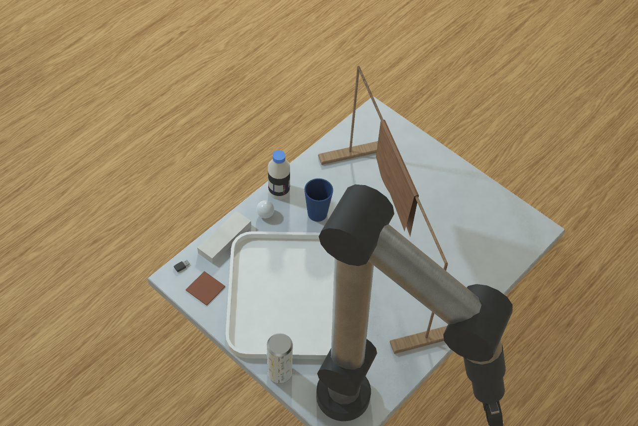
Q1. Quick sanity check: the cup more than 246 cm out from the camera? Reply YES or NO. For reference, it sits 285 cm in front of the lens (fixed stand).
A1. YES

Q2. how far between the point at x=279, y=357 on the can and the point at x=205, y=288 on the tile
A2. roughly 40 cm

